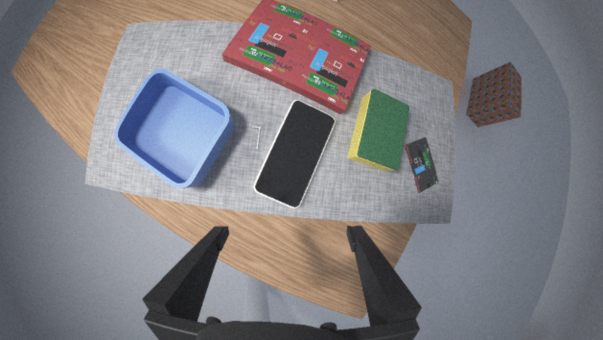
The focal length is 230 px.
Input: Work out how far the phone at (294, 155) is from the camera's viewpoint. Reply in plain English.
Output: The distance between the lens and the phone at (294, 155) is 30.7 centimeters.
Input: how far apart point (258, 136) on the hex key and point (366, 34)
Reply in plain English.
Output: The 3D distance between point (258, 136) on the hex key and point (366, 34) comes to 27.2 centimeters.
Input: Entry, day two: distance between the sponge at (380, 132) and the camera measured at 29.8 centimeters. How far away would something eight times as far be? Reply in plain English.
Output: That would be 238.4 centimeters.
